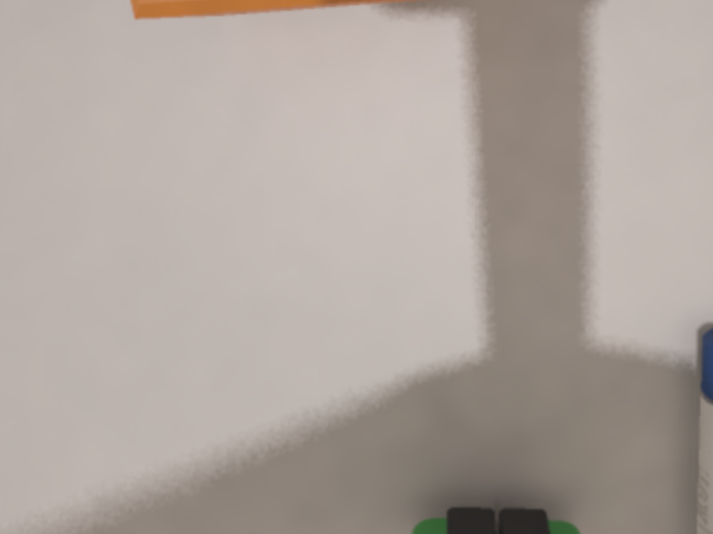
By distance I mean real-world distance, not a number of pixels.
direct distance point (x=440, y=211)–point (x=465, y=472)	4.9 cm.
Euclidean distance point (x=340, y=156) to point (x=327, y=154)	0.2 cm.
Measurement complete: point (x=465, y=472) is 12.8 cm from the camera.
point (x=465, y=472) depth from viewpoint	12.8 cm.
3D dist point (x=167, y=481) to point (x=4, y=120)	7 cm.
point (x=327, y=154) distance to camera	11 cm.
